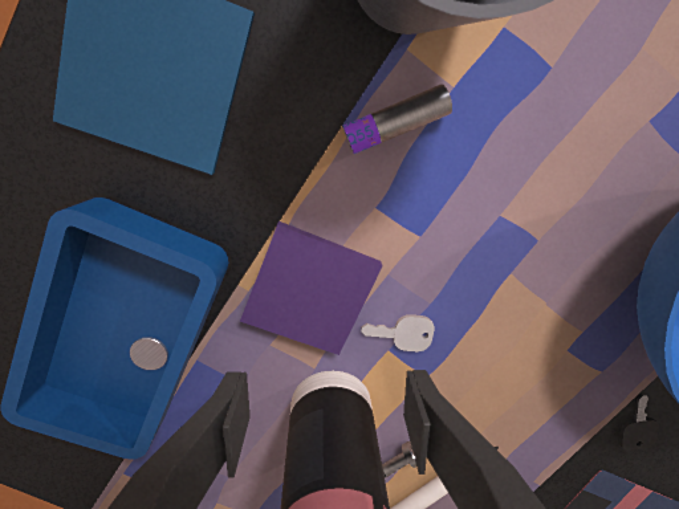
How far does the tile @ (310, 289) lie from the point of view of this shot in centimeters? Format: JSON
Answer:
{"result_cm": 21.6}
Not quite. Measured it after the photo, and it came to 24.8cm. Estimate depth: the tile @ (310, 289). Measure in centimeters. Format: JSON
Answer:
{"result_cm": 24.8}
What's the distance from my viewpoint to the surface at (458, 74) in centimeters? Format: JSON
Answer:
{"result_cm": 21.9}
